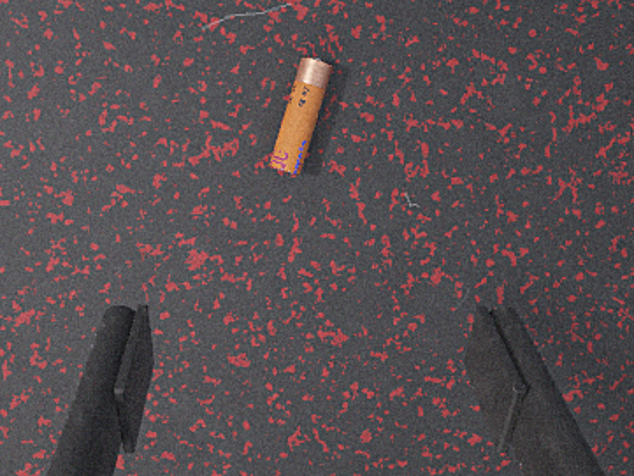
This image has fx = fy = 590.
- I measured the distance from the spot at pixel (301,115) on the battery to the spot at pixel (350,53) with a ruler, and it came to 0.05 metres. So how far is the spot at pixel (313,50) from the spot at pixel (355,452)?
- 0.24 metres.
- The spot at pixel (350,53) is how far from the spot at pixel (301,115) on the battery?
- 0.05 metres.
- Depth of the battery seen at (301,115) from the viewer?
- 0.31 metres.
